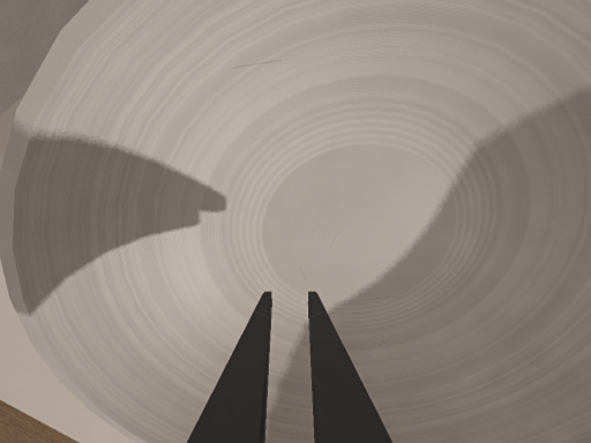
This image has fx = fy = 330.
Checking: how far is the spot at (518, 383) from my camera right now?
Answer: 132 millimeters
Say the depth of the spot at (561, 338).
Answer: 123 millimeters
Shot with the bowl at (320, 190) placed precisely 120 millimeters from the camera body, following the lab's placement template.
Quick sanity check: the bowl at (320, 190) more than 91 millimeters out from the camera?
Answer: yes
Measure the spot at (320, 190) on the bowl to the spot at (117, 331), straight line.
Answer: 84 millimeters
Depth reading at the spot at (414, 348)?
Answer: 151 millimeters
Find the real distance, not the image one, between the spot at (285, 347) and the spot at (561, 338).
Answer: 108 millimeters
